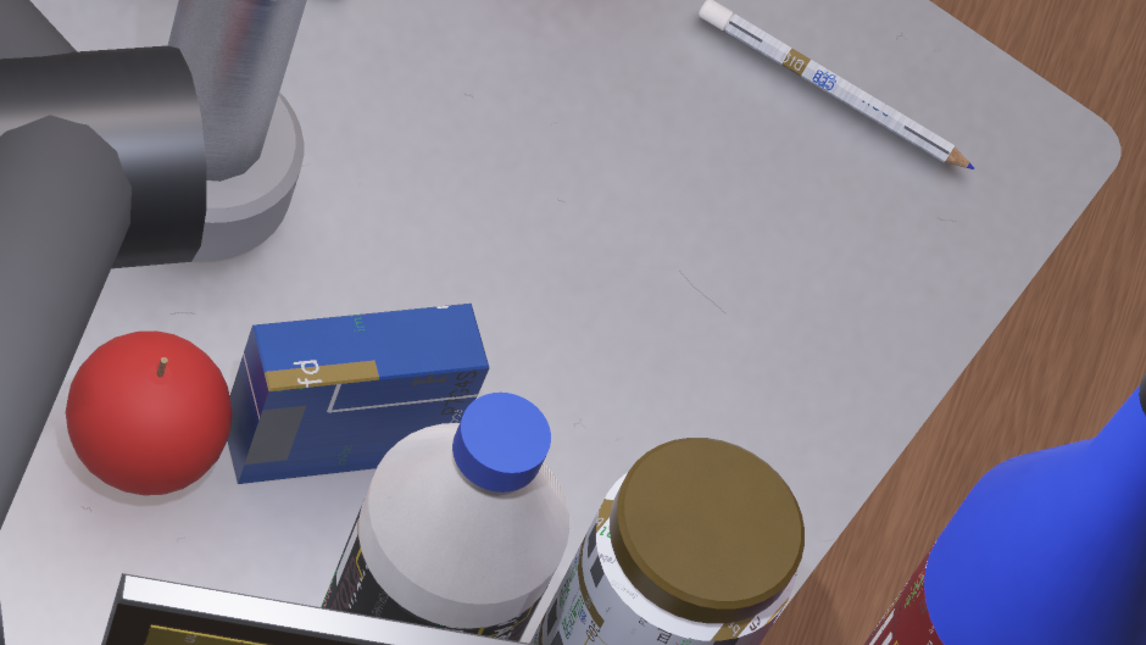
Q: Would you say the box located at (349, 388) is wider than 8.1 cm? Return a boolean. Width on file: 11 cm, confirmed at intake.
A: True
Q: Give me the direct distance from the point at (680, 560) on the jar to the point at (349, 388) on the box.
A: 18.3 cm.
